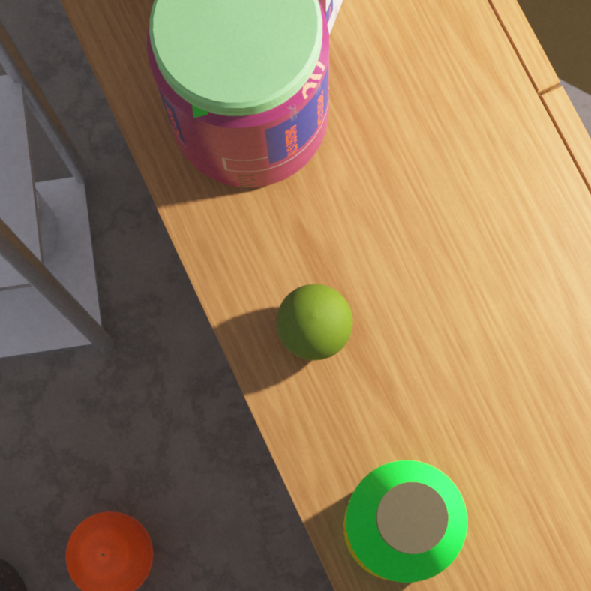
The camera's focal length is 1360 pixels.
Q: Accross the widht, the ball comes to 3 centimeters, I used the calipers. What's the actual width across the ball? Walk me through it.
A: Real span ≈ 3.0 cm (as stated)
Answer: 3.0 cm
